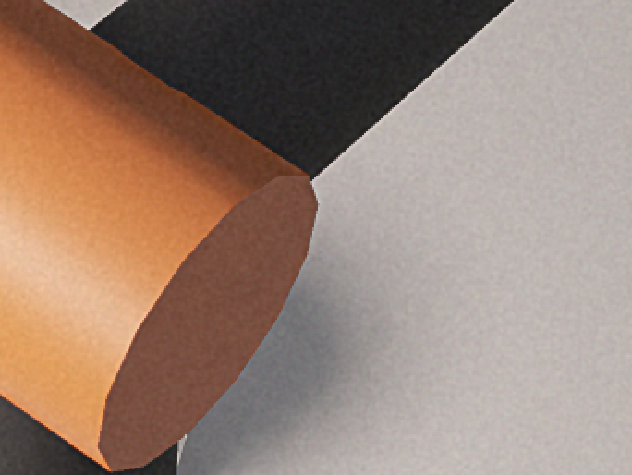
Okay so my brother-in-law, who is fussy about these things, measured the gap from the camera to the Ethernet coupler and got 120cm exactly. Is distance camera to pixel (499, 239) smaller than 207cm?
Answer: Yes.
